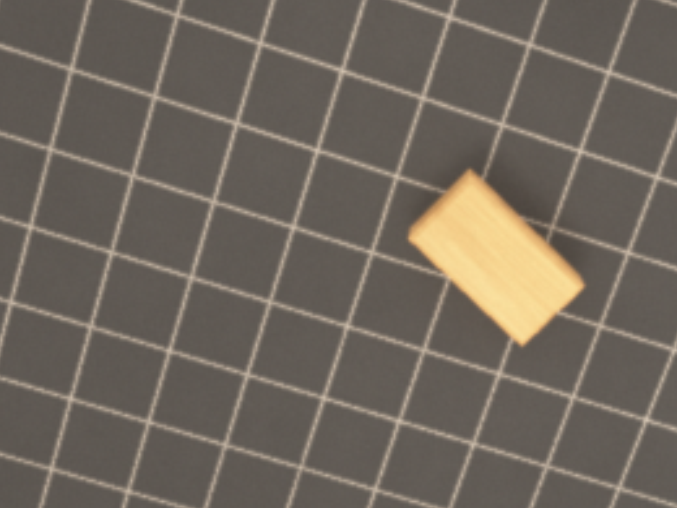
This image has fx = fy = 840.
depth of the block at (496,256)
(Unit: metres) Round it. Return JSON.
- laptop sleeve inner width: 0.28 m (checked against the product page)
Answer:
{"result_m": 0.24}
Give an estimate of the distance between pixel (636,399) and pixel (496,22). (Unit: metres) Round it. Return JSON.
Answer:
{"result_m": 0.13}
